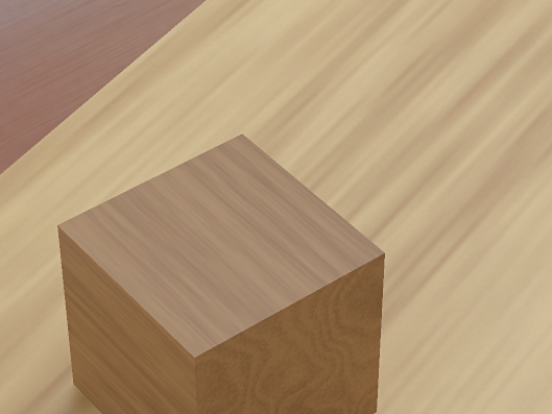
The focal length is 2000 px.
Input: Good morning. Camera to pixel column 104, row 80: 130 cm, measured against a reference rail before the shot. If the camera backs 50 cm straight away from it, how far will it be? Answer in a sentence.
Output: That would be 180 cm.
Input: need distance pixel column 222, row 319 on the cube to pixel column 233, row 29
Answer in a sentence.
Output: A straight line from pixel column 222, row 319 on the cube to pixel column 233, row 29 would be 19.8 cm long.
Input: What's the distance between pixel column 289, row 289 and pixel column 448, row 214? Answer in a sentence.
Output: Pixel column 289, row 289 and pixel column 448, row 214 are 11.7 cm apart.
